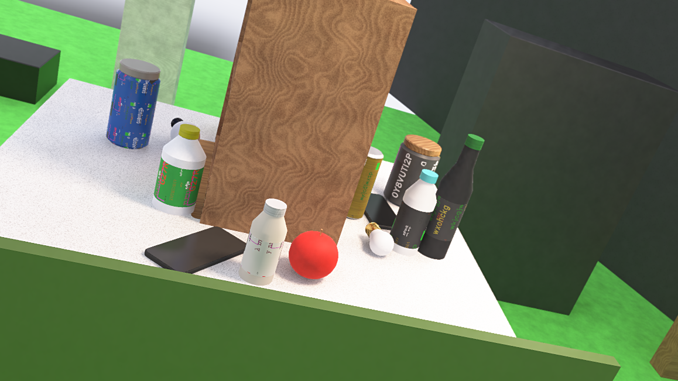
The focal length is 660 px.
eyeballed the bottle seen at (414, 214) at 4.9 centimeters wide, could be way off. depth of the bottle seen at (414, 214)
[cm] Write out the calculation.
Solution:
True size ≈ 5.5 cm
Opposite edges: (400, 206), (429, 217)
Size in the image = √((429 - 400)² + (217 - 206)²) = 31 px
Distance = focal length · true size / size in the image = 660 · 5.5 / 31 = 117.1 cm
